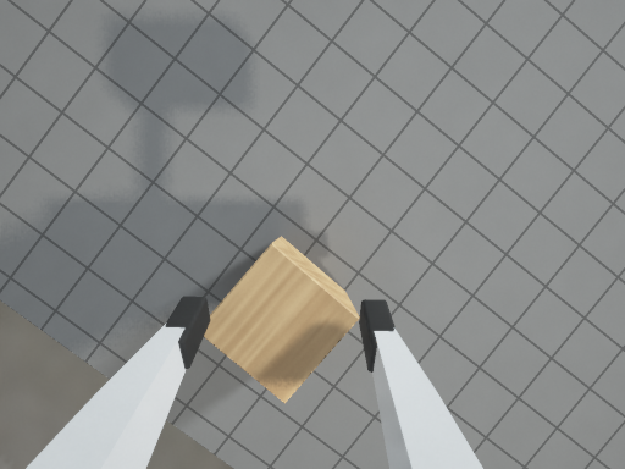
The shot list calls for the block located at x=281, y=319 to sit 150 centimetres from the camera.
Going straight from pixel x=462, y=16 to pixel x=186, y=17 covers 15.4 centimetres.
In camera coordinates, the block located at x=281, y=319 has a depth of 12.5 centimetres.
